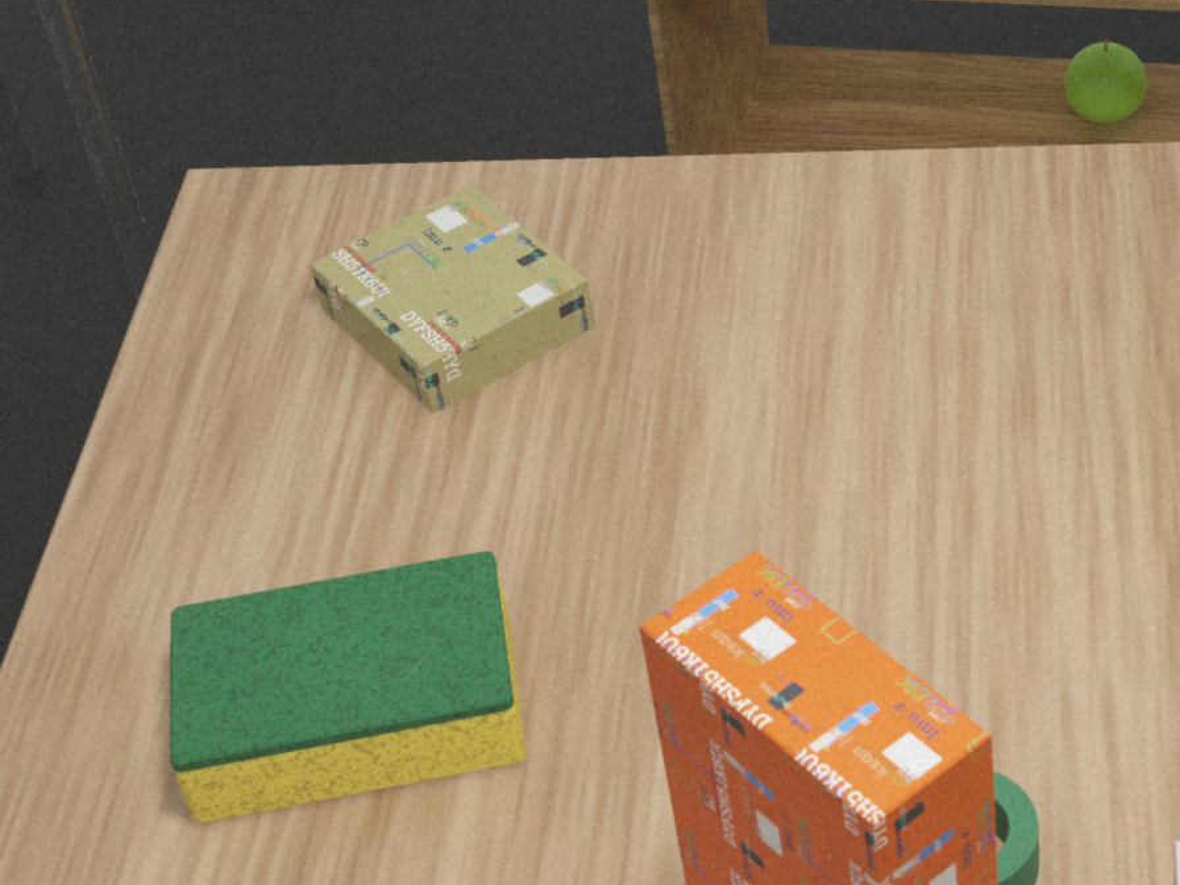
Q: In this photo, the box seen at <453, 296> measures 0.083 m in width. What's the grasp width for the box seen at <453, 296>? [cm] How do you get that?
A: Real span = 8.3 cm (from the question)
So the width is 8.3 cm.
